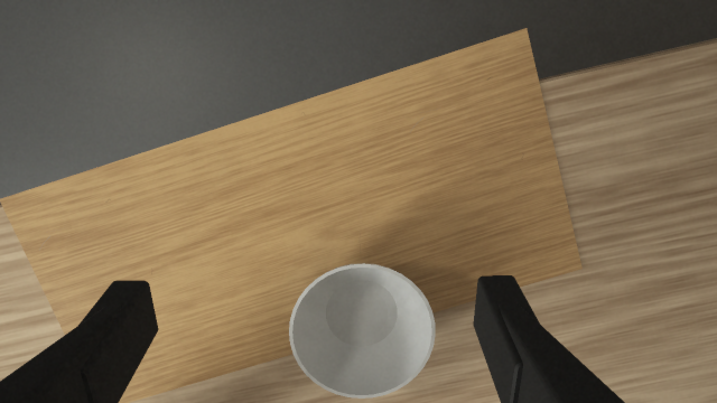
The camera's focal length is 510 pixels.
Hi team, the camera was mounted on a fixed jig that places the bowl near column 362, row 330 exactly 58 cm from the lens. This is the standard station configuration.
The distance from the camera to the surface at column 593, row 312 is 58.5 cm.
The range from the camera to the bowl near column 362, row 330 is 58 cm.
